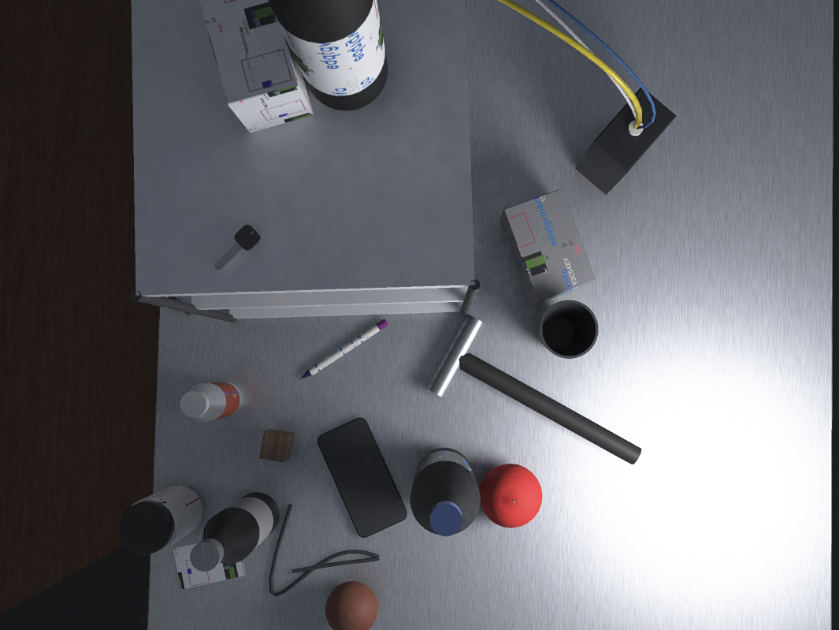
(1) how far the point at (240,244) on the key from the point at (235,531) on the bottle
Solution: roughly 0.342m
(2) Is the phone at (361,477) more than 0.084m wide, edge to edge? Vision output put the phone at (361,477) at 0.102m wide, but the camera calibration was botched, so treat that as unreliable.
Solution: no
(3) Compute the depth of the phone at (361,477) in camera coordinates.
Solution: roughly 1.036m
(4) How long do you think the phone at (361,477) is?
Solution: roughly 0.145m
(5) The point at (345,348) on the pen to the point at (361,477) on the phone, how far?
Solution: roughly 0.169m
